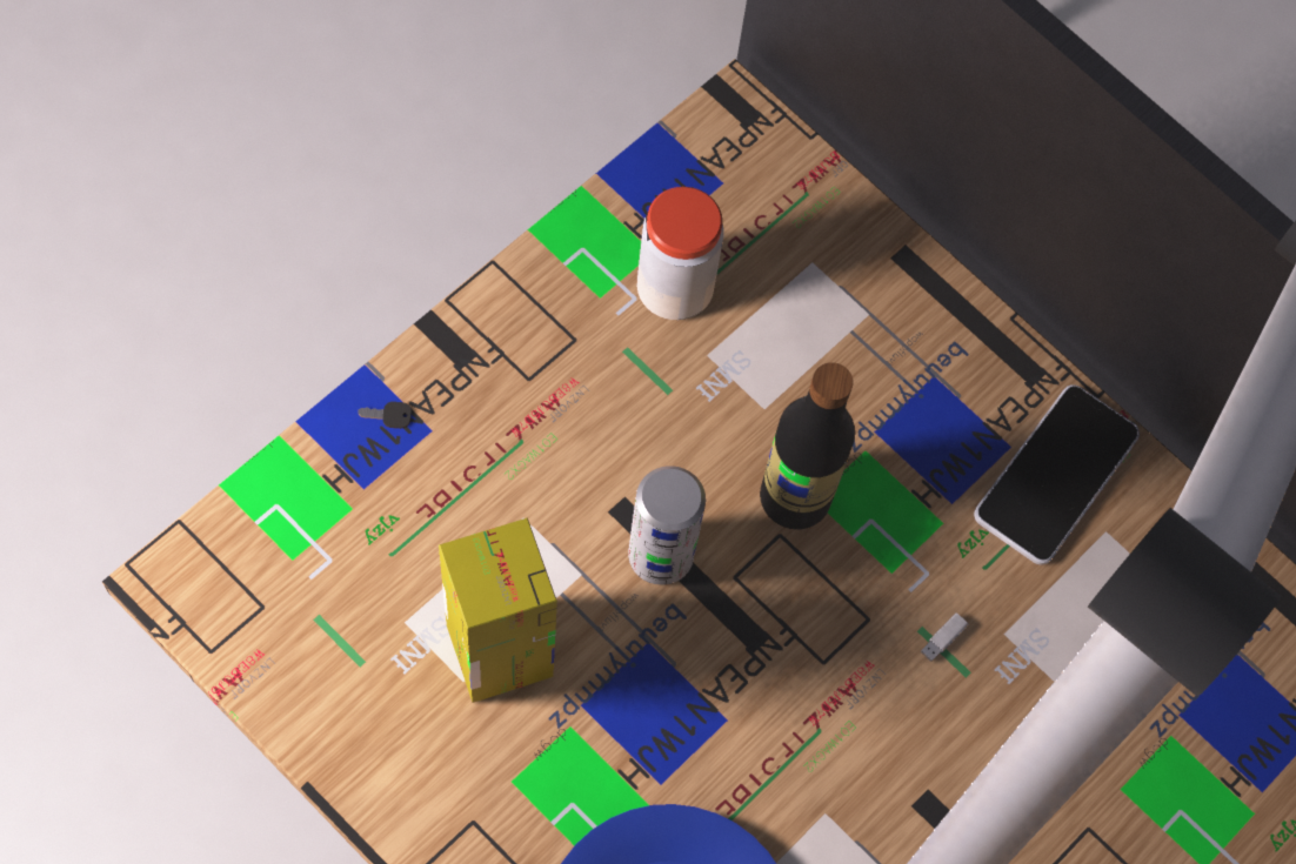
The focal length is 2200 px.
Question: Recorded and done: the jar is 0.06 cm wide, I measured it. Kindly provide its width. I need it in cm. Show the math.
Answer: 0.06 cm can't be right, so I'll go by the picture.
Depth ~ 177.5 cm
Endpoints: (641, 247), (719, 258)
Apparent size = sqrt((719 - 641)**2 + (258 - 247)**2) = 79 px
Actual size = depth * apparent size / focal length = 177.5 * 79 / 2200 = 6.4 cm
